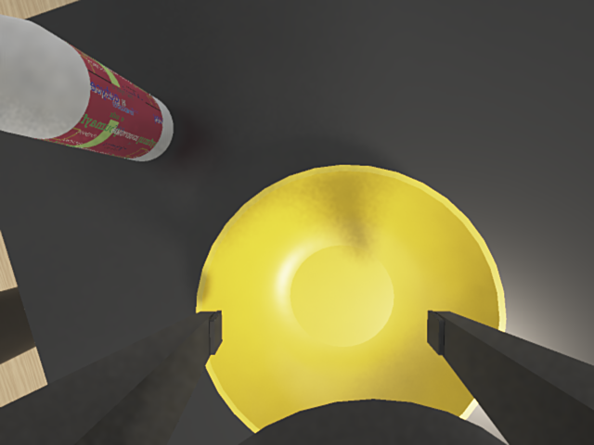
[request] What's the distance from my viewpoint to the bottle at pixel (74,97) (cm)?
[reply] 14 cm.
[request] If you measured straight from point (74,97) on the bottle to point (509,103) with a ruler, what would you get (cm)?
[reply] 23 cm.
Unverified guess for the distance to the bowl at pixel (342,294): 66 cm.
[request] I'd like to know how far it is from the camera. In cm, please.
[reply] 23 cm.
